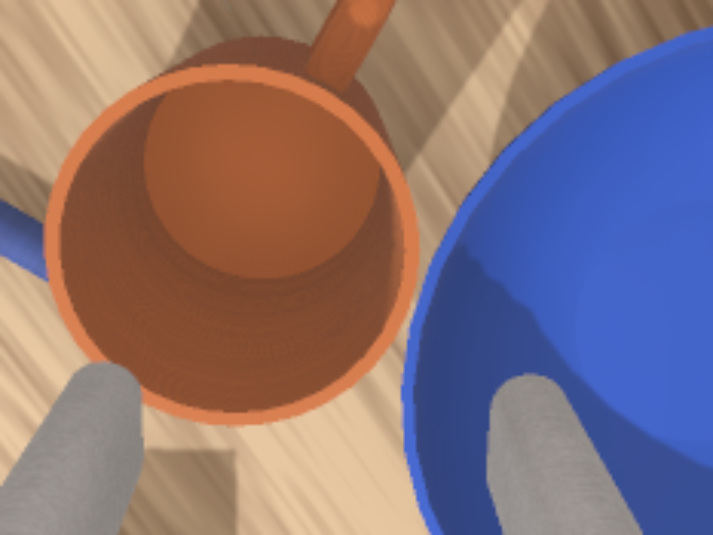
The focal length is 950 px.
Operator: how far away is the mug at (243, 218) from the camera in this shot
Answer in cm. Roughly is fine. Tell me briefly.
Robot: About 28cm.
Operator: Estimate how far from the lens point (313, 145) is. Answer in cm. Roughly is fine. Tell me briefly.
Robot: 27cm or so.
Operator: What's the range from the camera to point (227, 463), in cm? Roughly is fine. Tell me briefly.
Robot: Depth: 31cm.
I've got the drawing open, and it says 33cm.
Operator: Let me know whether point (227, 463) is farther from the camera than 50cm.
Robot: No
